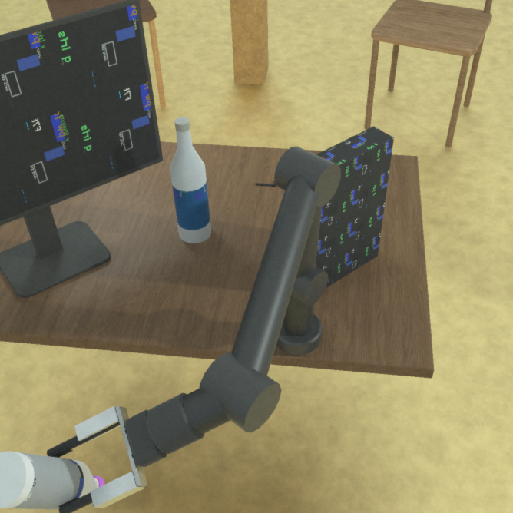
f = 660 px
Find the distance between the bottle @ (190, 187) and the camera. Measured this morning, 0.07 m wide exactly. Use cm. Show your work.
Actual size = 7.0 cm (from the question)
Edge pixels: (172, 182), (205, 178)
Apparent size = sqrt((205 - 172)^2 + (182 - 178)^2) = 33 px
Distance = focal length * actual size / apparent size = 660 * 7.0 / 33 = 140.0 cm
